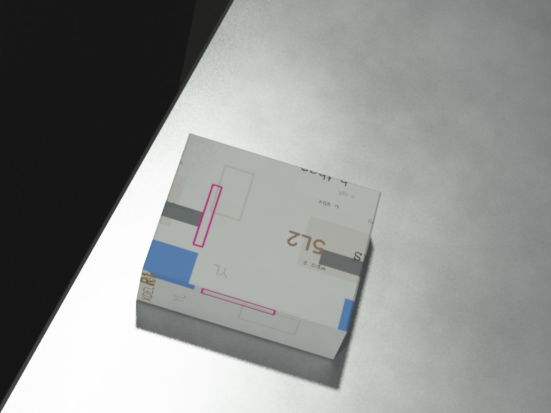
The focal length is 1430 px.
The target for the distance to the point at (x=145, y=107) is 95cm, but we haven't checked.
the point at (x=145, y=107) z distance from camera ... 119.9cm.
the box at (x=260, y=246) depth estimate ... 56.3cm.
